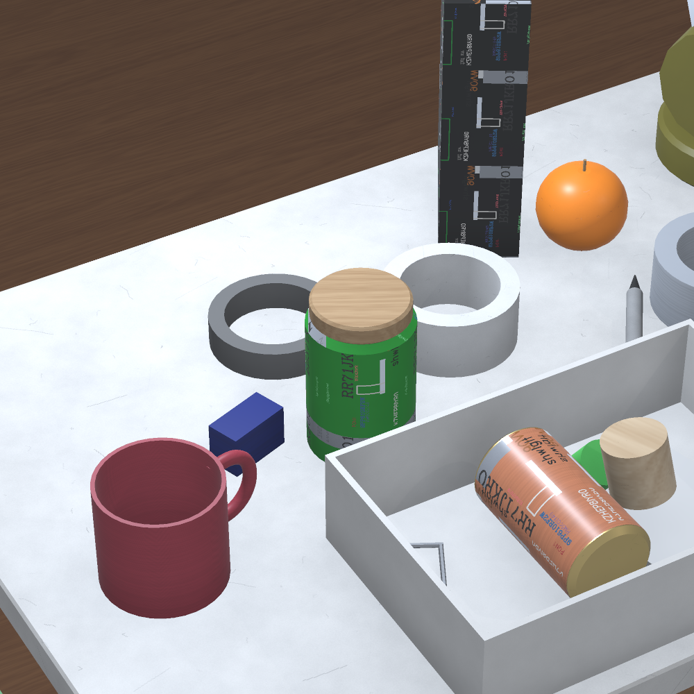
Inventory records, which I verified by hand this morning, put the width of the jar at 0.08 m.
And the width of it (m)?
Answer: 0.08
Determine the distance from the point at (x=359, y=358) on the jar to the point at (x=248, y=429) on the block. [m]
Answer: 0.11
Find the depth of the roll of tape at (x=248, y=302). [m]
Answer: 1.93
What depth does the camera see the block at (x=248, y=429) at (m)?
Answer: 1.77
